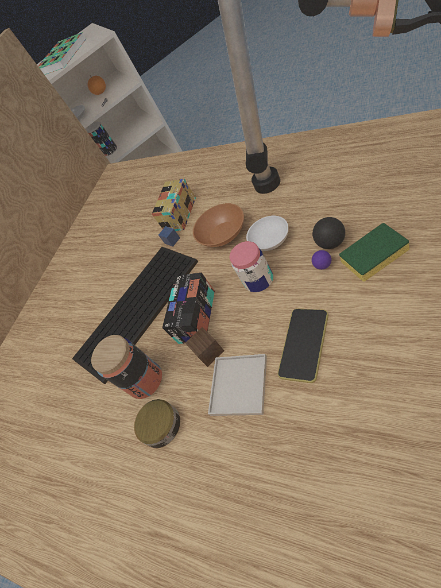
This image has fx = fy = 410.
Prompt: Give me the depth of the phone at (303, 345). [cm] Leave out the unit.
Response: 77

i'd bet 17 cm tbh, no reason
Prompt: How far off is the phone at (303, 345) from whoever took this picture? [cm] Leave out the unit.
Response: 77

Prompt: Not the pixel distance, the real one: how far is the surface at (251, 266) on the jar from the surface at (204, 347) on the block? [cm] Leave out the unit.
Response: 18

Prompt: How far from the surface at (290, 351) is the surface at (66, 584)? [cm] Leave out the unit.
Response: 55

